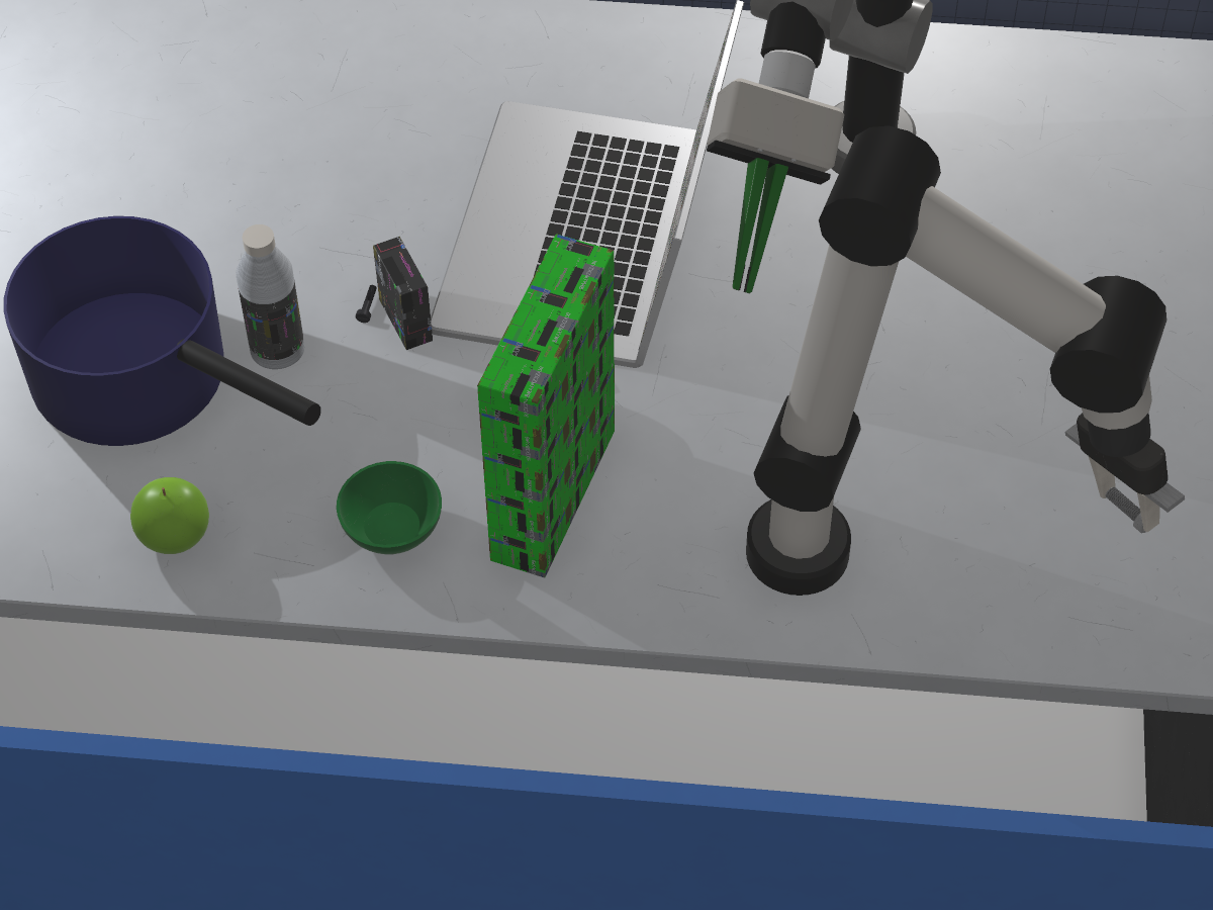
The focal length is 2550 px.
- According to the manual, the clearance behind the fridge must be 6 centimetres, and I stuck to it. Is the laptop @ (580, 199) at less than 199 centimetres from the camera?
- No.
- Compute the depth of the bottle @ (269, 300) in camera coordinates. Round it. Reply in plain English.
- It's 246 centimetres away.
